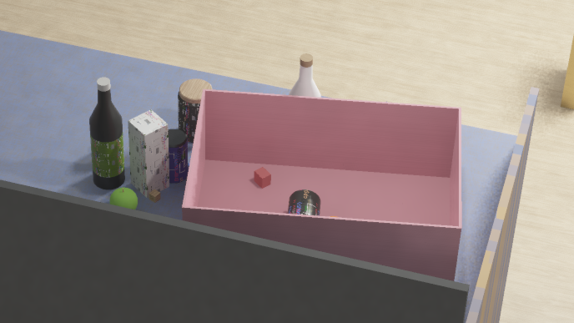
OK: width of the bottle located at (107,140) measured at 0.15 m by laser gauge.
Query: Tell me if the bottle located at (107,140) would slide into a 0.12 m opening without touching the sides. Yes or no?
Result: No.
